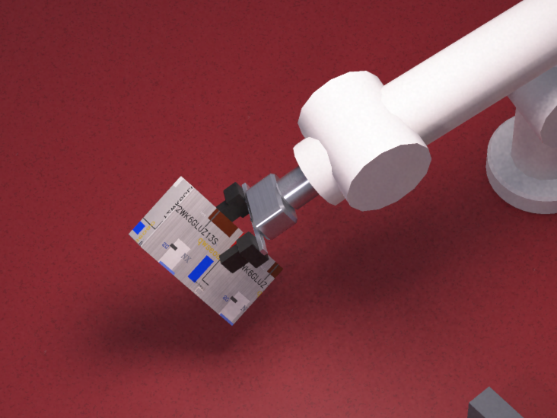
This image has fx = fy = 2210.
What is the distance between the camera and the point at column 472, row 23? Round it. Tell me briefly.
3 m.
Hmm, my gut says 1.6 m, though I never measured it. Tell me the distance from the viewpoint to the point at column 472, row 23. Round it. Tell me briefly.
3 m or so.
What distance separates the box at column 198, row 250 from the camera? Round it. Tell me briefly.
It's roughly 2.6 m from the lens.
